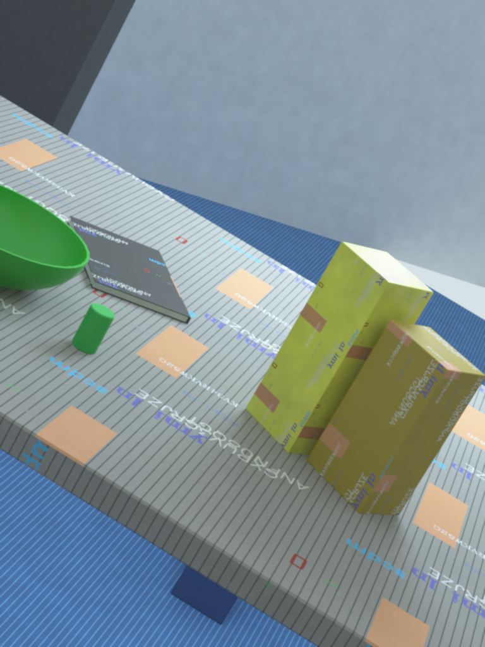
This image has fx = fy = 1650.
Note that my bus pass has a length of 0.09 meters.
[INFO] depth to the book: 1.85 meters
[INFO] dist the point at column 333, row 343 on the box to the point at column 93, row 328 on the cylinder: 0.24 meters
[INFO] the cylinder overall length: 0.05 meters
